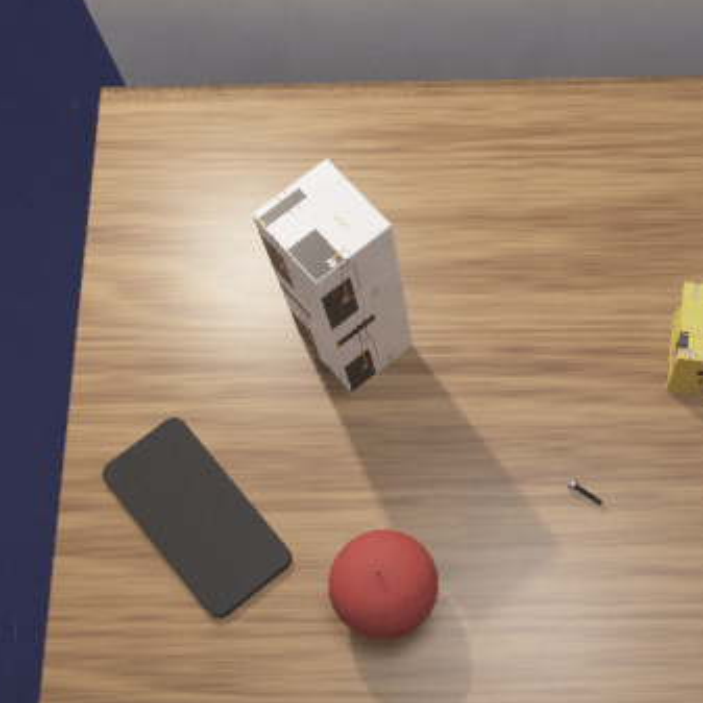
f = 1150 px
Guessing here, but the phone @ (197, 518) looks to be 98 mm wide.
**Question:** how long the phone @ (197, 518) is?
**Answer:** 160 mm end to end.

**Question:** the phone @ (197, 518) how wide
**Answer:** Somewhere near 77 mm.

